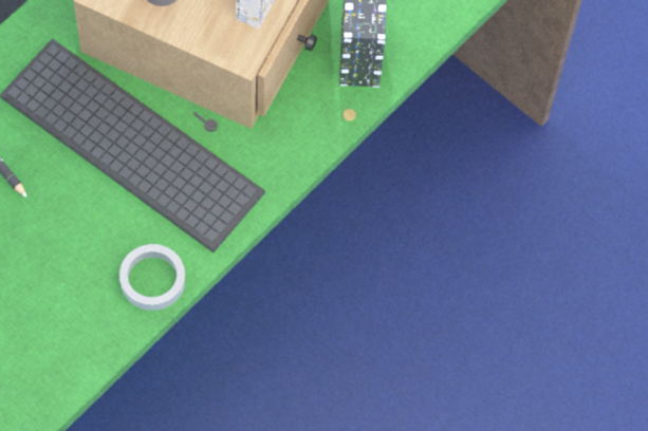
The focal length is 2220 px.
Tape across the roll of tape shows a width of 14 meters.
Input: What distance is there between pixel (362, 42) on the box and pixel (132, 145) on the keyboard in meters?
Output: 0.4 meters.
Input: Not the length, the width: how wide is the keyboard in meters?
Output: 0.13 meters.
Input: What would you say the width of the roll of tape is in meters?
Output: About 0.1 meters, going by the photo. Is 14 meters a typo?
